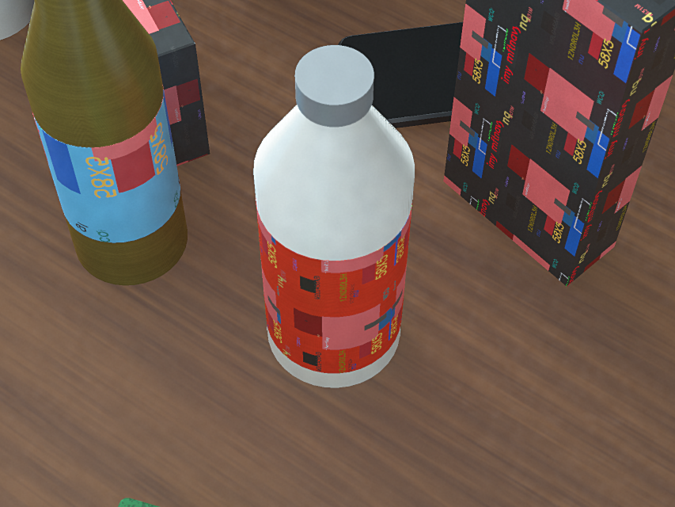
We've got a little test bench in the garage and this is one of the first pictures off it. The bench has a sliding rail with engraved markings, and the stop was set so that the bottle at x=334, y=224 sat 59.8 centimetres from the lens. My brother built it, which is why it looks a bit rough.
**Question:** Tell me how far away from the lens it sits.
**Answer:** I'll go with the given 59.8 centimetres.

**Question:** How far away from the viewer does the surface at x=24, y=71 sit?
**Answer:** 64.2 centimetres from the camera.

